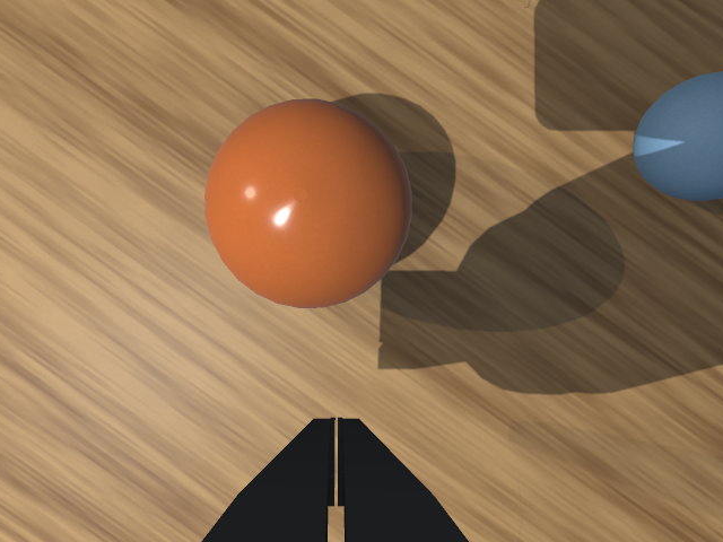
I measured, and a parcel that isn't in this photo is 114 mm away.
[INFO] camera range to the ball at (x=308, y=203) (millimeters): 113
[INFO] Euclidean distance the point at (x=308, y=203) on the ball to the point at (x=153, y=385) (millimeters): 119
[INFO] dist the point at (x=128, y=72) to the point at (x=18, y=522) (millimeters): 195
